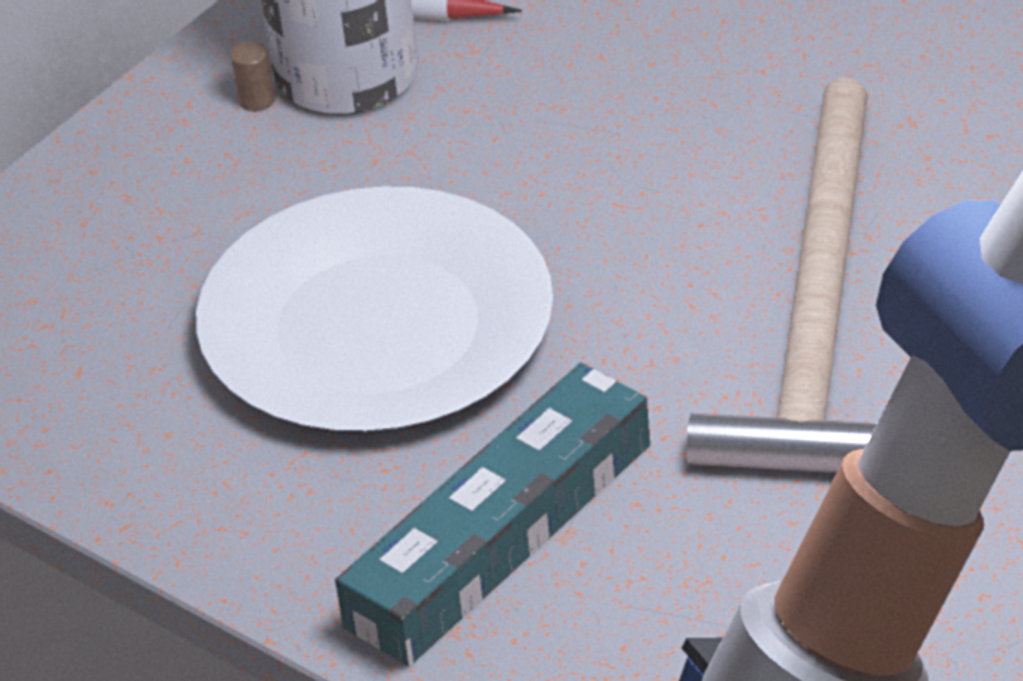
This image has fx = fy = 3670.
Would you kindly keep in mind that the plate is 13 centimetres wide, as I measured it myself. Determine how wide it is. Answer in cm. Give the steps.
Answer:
True size ~ 13.0 cm (as stated)
No estimate is needed, so the answer is 13.0 cm.
